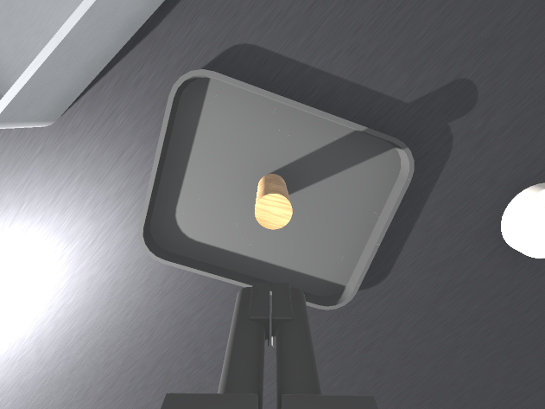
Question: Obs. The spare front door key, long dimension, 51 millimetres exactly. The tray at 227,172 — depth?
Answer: 336 millimetres

